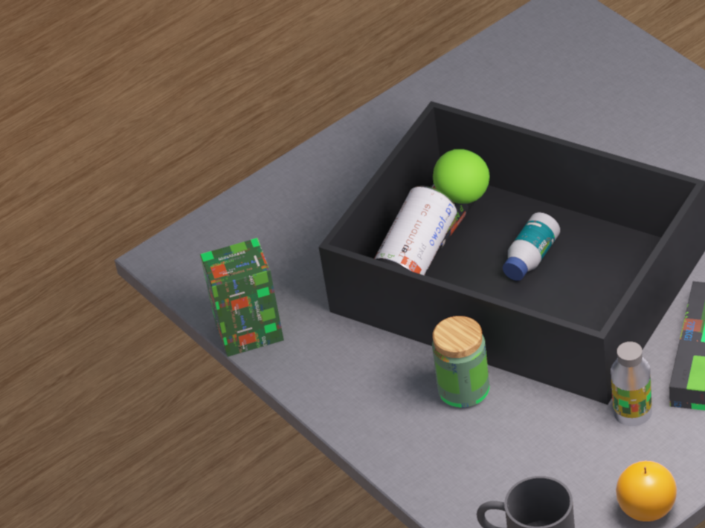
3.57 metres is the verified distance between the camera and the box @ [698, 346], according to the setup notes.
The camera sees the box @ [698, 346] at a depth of 3.57 metres.
